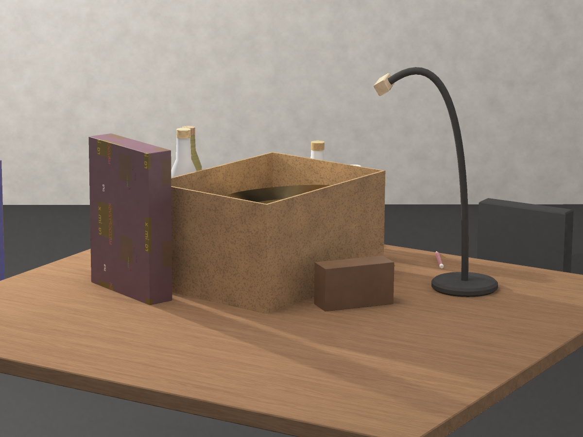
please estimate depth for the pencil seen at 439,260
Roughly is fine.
around 4.1 meters
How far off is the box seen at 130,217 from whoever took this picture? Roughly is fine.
around 3.8 meters
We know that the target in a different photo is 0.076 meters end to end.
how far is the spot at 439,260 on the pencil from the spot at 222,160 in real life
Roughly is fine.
around 3.3 meters
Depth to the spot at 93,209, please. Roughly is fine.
around 3.9 meters
